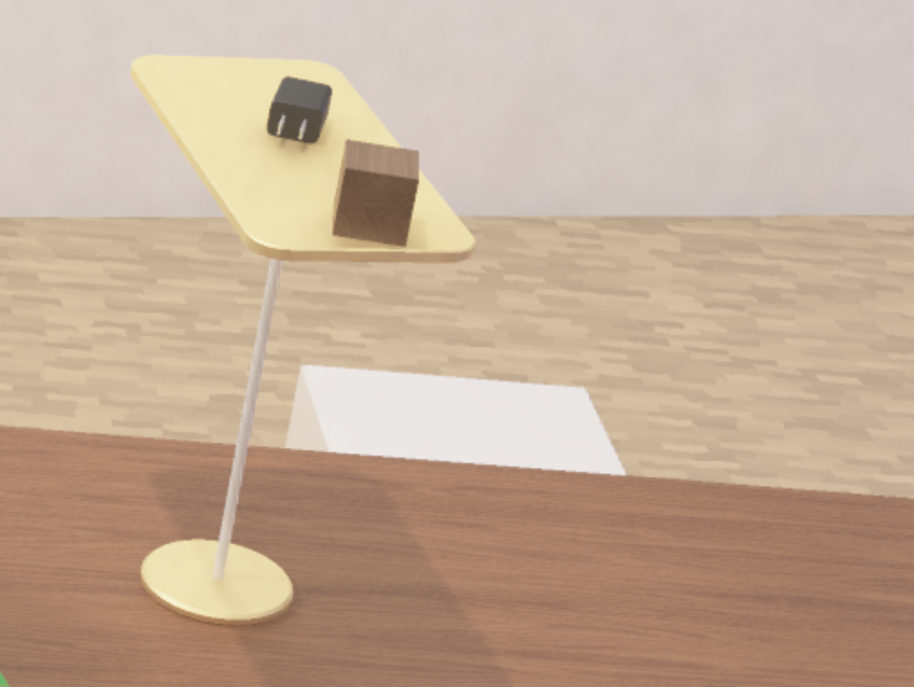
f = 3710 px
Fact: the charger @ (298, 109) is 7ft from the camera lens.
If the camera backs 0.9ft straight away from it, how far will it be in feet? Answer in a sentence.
Going by the figure you gave, it's 7.9ft.
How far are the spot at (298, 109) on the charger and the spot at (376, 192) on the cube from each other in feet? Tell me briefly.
Straight line: 0.4ft.
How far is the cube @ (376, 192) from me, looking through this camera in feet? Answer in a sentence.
The depth is 6.6ft.
